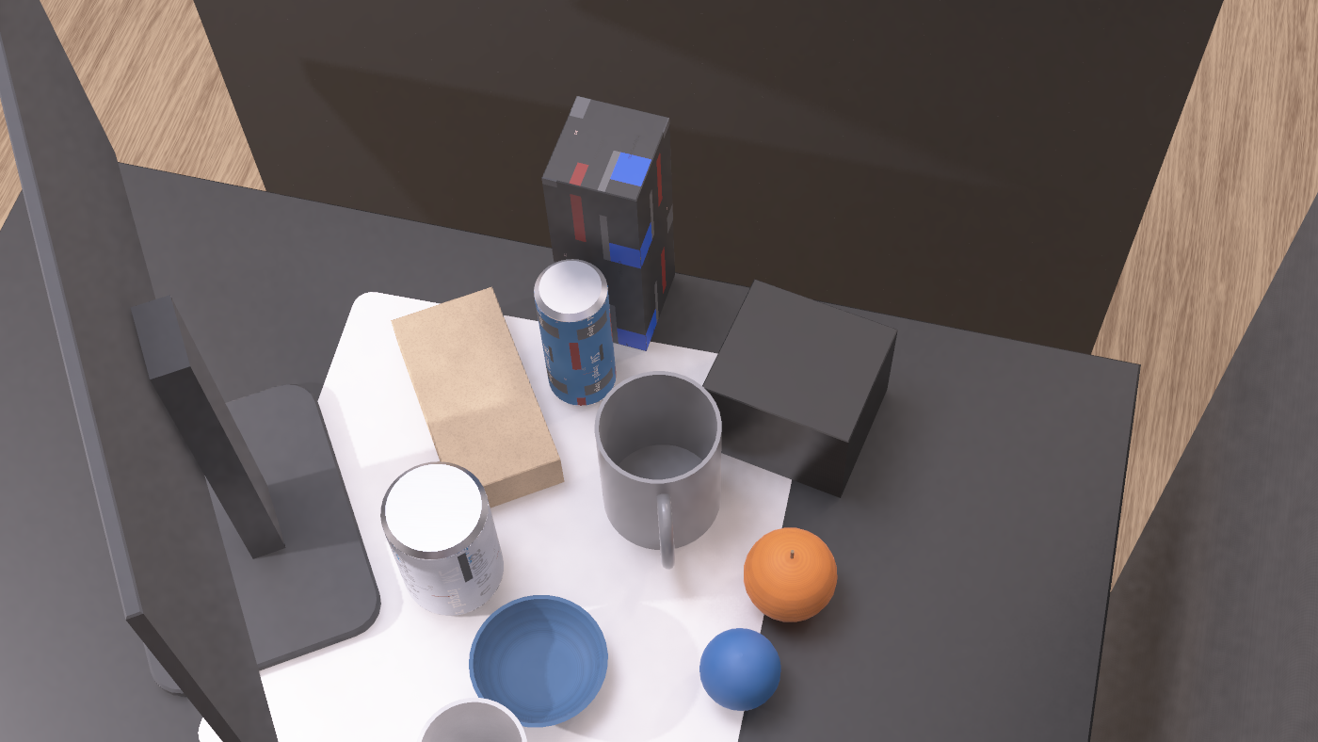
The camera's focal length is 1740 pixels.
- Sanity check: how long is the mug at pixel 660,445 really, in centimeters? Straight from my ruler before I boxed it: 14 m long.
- That 14 m doesn't fit this picture. I'd estimate 13.5 centimeters.
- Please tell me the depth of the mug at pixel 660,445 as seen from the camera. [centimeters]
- 132.4 centimeters.
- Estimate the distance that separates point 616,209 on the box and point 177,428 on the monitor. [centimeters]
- 33.1 centimeters.
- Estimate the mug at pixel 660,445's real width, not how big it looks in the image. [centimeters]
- 8.4 centimeters.
